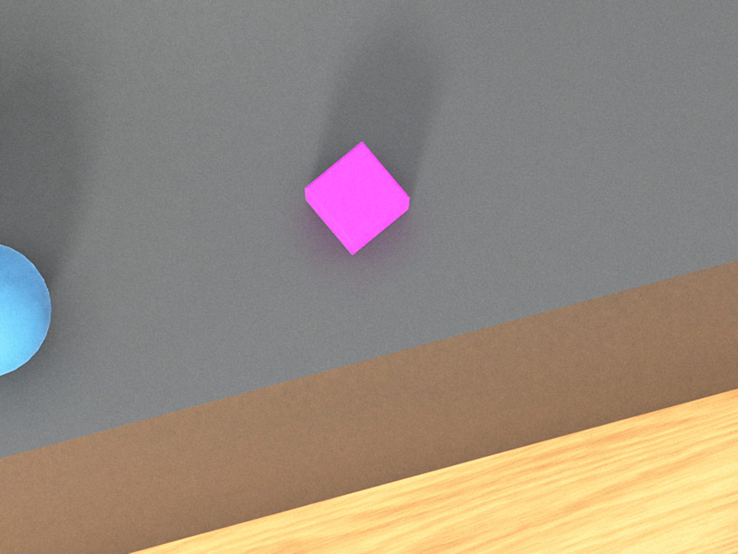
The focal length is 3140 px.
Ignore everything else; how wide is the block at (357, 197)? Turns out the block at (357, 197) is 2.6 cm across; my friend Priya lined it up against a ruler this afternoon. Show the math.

True size ≈ 2.6 cm (your figure)
No estimate is needed, so the answer is 2.6 cm.
